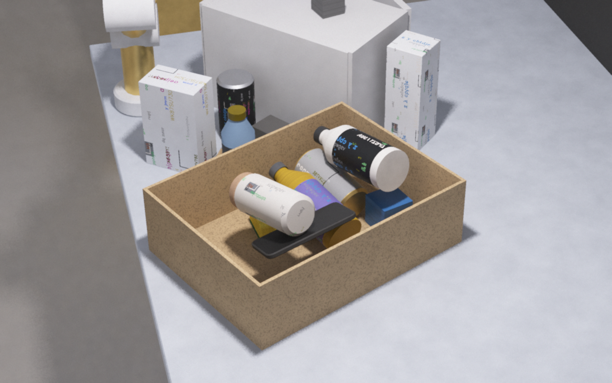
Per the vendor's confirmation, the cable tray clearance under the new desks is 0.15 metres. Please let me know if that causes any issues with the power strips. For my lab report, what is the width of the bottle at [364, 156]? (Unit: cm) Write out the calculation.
Distance ≈ 195.1 cm
Edge pixels: (350, 173), (369, 135)
Apparent size = √((369 - 350)² + (173 - 135)²) = 42 px
Focal length ≈ 1230 px
Physical size = distance · apparent size / focal length = 195.1 · 42 / 1230 = 6.7 cm
